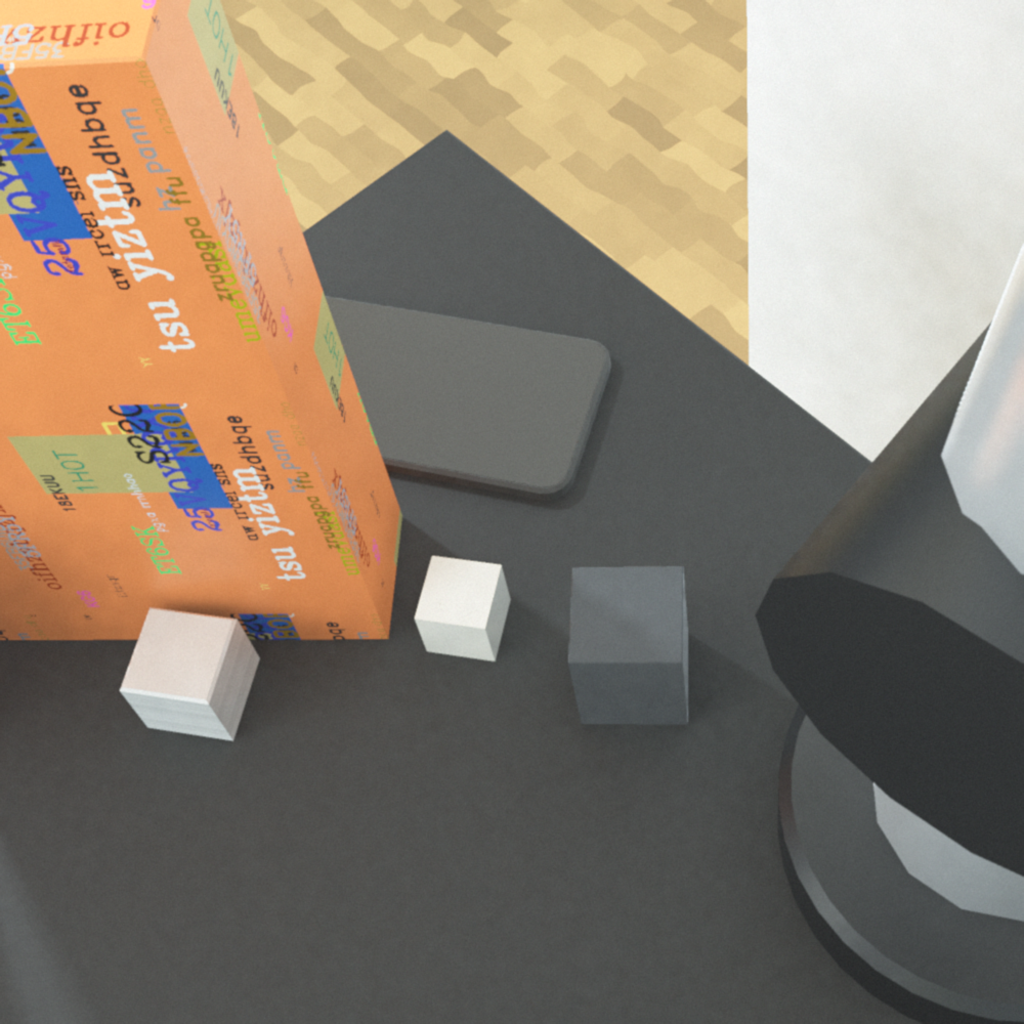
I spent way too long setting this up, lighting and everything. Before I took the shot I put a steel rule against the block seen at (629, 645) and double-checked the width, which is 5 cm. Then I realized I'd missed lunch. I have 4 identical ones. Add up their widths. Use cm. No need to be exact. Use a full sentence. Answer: That would be 20 cm.
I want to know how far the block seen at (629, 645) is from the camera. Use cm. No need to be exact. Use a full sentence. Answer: Seen from the camera, the block seen at (629, 645) lies at a depth of 69 cm.
